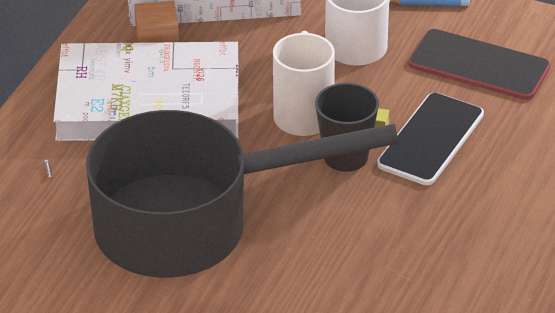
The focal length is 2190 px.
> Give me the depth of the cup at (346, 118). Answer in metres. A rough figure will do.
2.5 metres
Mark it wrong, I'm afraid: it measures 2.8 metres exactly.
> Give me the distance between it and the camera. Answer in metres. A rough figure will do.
2.8 metres
